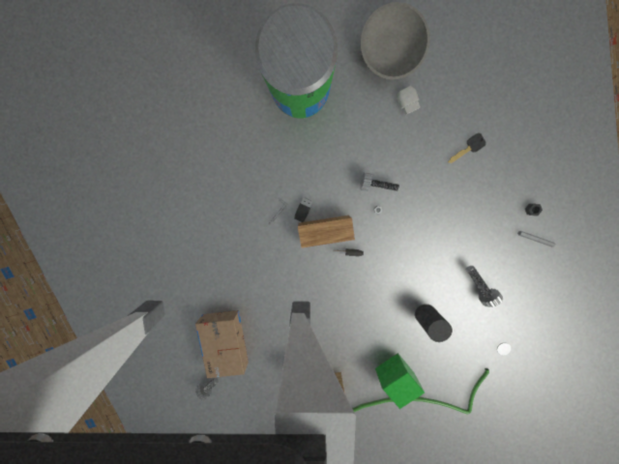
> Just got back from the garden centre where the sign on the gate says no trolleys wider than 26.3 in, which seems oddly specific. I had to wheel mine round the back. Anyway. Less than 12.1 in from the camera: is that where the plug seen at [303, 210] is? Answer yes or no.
No
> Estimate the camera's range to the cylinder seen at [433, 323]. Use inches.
14.2 in
